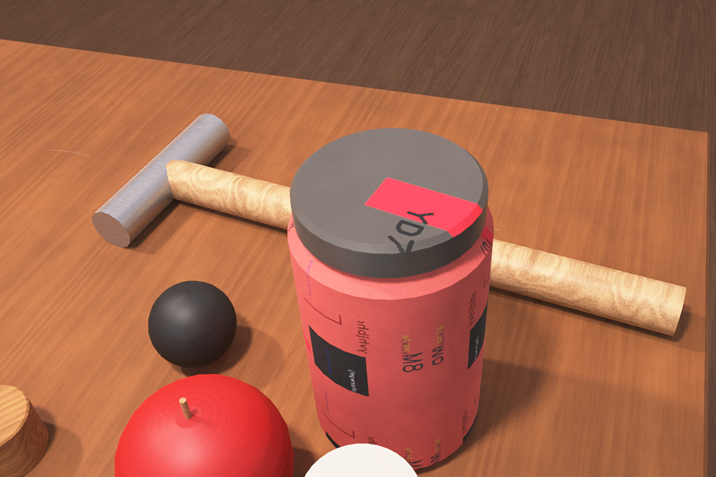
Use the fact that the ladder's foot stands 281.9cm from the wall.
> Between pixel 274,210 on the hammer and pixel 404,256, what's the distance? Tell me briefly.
Around 20.5cm.
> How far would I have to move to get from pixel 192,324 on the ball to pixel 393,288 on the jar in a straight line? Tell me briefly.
Close to 13.6cm.
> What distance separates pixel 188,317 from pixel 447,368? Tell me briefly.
Somewhere around 13.2cm.
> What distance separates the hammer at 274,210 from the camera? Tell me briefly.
42.6cm or so.
